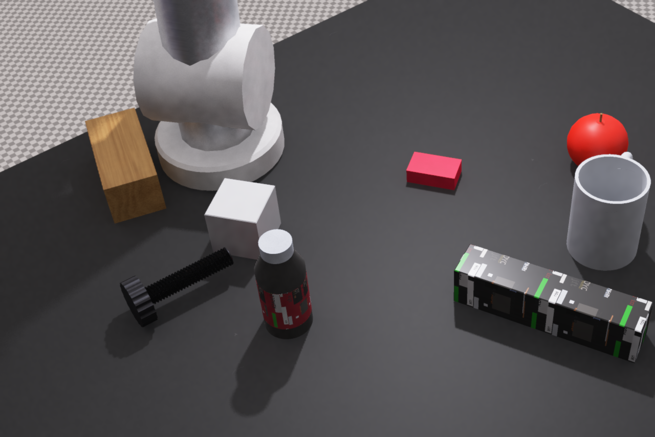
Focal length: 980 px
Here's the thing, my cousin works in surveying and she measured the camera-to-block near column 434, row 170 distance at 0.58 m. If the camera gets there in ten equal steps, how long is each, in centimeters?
It works out to 5.8 centimetres.
